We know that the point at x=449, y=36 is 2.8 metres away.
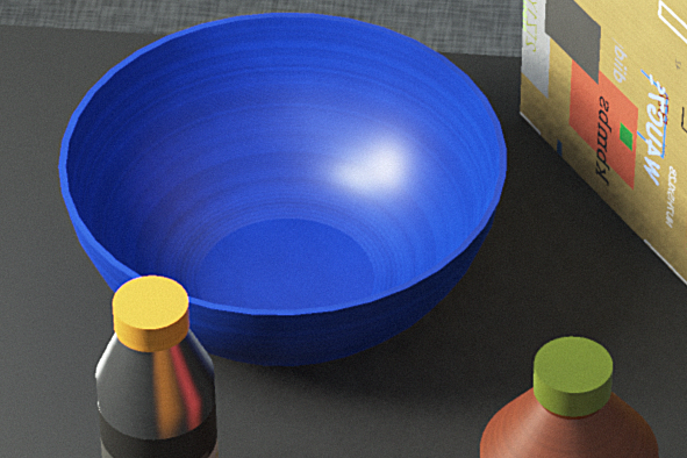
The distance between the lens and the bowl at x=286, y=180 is 1.51 metres.
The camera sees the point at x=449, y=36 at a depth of 2.8 metres.
